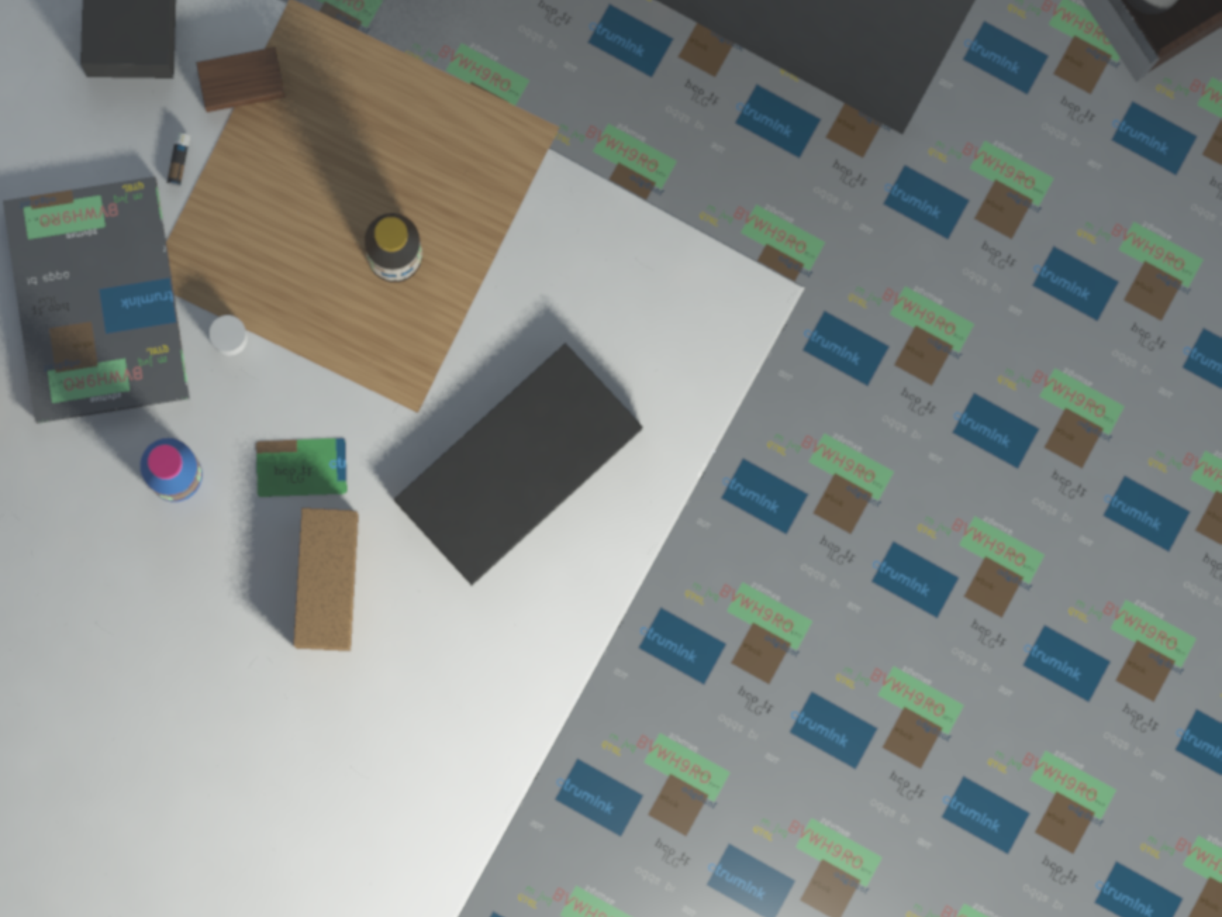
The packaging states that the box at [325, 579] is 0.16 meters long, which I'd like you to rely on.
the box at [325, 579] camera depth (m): 4.44
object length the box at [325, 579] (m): 0.16
